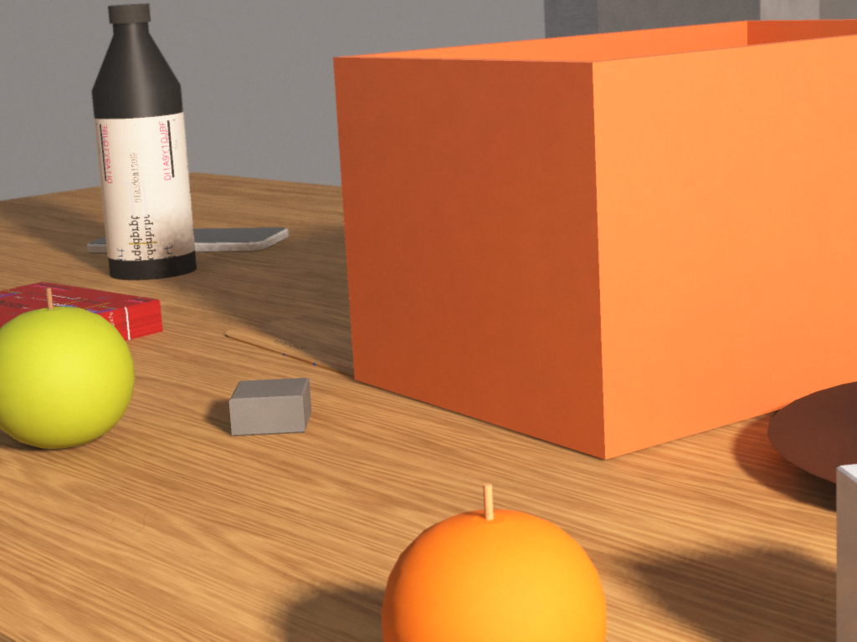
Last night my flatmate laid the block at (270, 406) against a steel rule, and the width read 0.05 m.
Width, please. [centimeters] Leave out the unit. 5
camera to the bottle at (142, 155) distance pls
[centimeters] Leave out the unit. 150.5
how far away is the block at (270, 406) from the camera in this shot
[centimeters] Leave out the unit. 98.1
